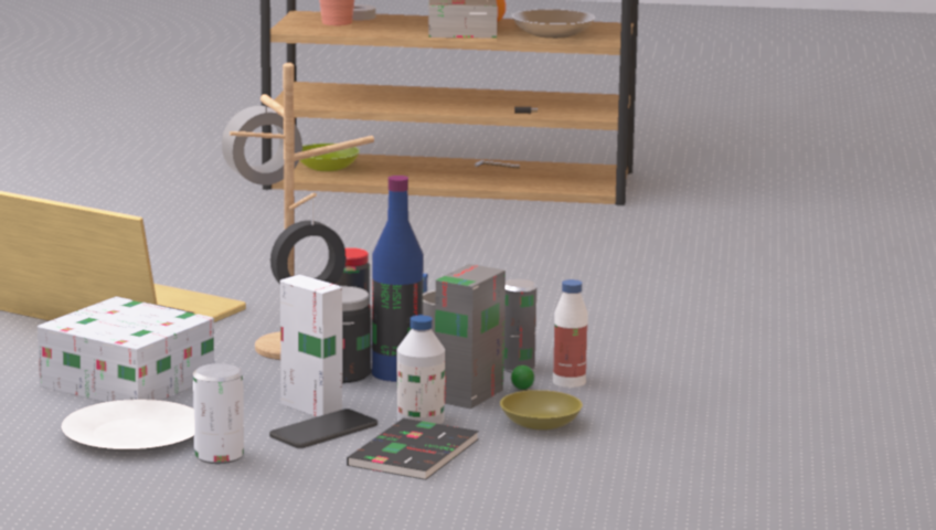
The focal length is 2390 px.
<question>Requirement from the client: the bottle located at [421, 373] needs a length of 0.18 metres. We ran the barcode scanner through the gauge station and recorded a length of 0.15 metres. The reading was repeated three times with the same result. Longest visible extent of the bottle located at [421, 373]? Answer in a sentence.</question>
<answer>The span of the bottle located at [421, 373] along its longest direction is 0.15 metres.</answer>
